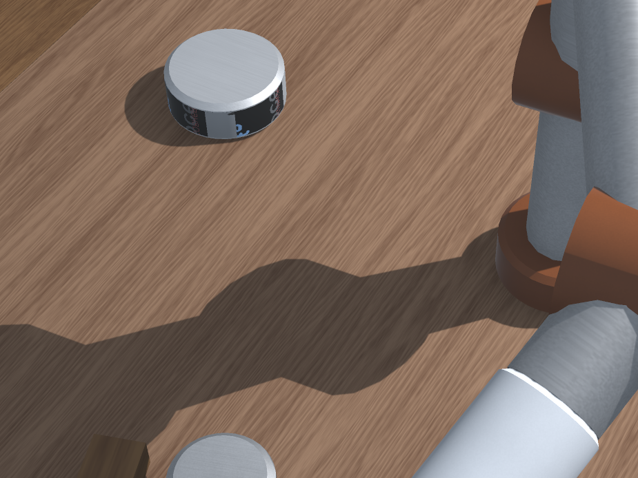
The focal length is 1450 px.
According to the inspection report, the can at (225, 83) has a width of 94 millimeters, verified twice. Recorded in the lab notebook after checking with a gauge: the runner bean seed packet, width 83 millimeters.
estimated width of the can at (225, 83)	94 millimeters.
